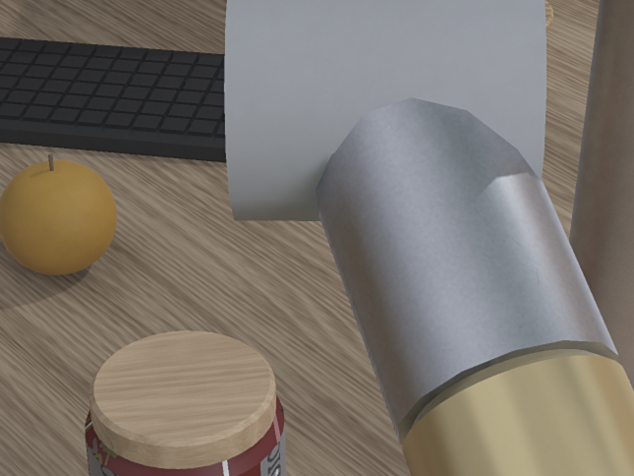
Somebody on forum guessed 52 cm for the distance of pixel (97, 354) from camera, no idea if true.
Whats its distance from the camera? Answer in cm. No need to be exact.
93 cm
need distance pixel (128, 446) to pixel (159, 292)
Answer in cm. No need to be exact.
33 cm
